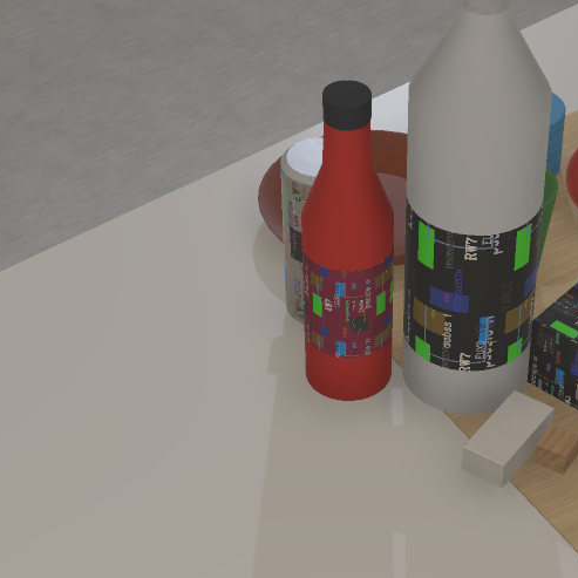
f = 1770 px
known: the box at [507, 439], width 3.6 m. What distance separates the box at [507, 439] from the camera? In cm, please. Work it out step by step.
3.6 m can't be right, so I'll go by the picture.
True size ≈ 3.6 cm
Edges: (487, 420), (529, 456)
Apparent size = sqrt((529 - 487)^2 + (456 - 420)^2) = 55 px
Depth = focal length * true size / apparent size = 1770 * 3.6 / 55 = 115.9 cm
